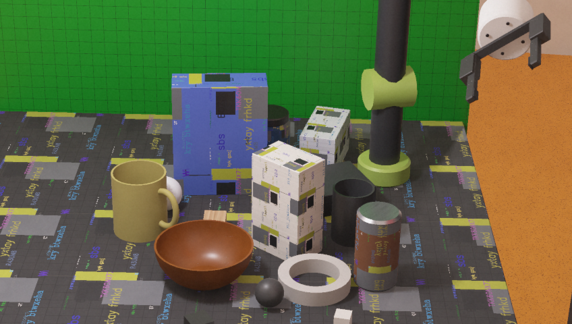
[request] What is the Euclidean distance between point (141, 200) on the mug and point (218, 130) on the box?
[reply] about 0.7 feet
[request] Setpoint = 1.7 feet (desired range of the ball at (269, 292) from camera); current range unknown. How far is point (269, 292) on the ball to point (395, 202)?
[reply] about 1.3 feet
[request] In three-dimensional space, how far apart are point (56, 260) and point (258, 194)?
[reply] about 1.1 feet
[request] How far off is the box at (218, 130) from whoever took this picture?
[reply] about 6.6 feet
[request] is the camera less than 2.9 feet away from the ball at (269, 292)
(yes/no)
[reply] no
